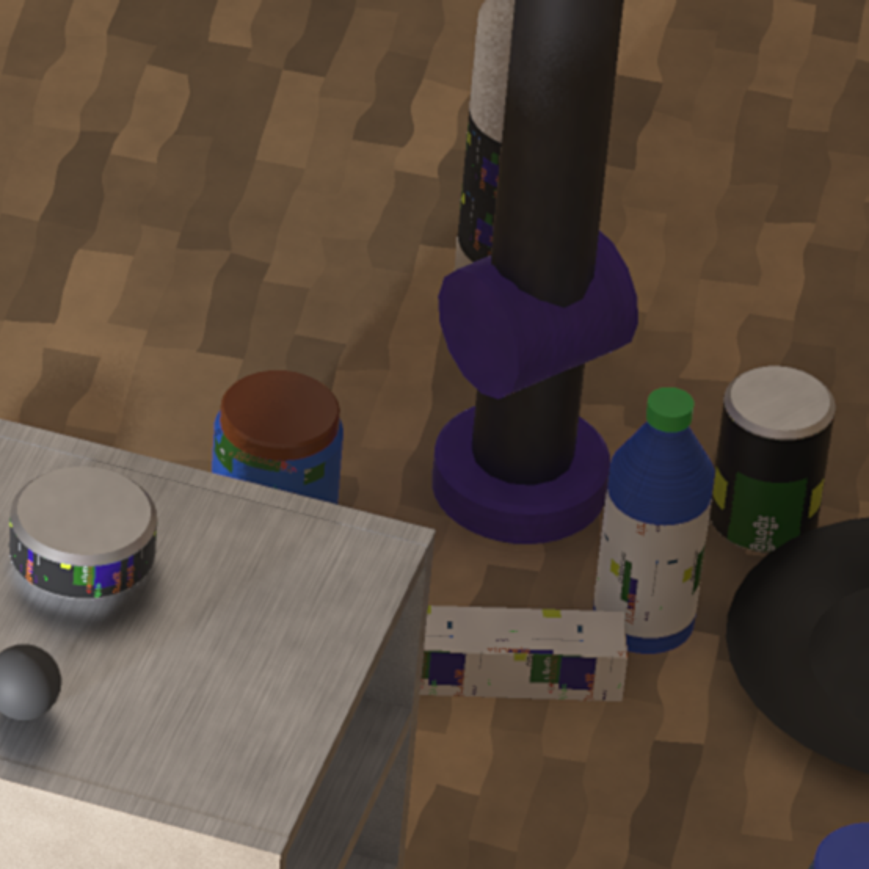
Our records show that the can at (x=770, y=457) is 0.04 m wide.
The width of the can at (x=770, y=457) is 0.04 m.
